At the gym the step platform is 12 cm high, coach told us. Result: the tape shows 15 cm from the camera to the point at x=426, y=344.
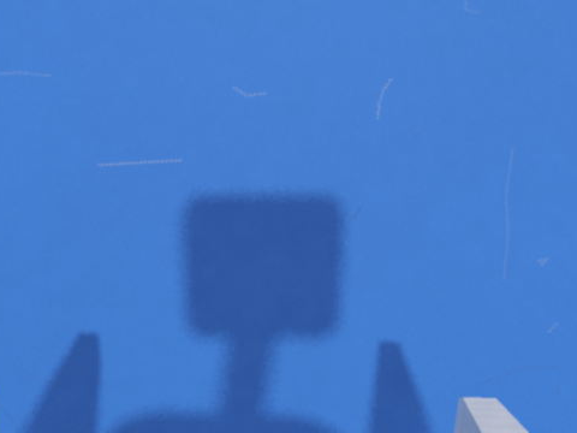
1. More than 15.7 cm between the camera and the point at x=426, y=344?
no
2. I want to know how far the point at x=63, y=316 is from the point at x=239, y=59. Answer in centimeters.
8.6 cm
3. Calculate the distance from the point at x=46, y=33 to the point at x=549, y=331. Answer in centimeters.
15.2 cm
